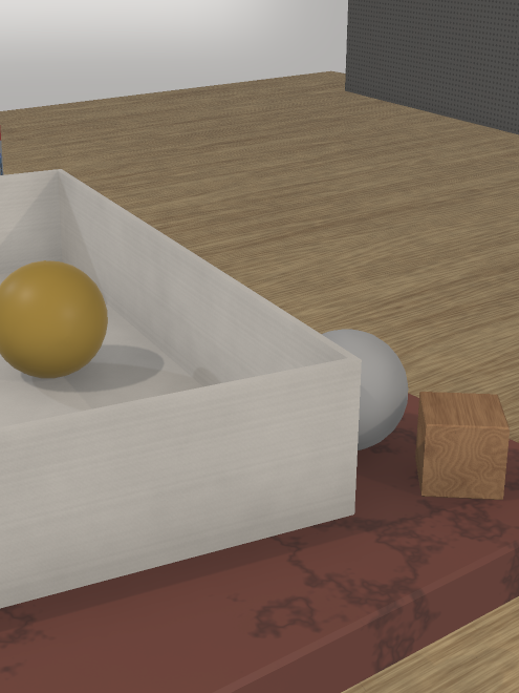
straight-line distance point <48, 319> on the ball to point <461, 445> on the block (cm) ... 22.9
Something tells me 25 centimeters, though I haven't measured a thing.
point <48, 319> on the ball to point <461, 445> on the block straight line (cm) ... 22.9
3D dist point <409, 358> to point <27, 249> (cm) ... 185.6
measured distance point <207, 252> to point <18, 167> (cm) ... 135.1
